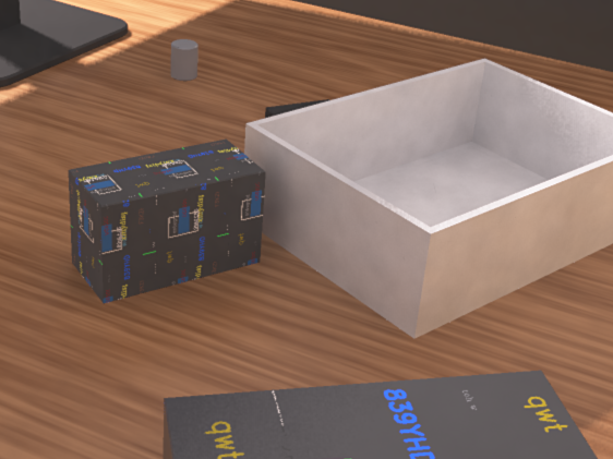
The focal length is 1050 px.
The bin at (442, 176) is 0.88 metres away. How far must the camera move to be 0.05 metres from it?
0.83 metres
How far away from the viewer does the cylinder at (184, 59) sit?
1.01 metres
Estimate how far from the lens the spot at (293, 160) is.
0.727 metres
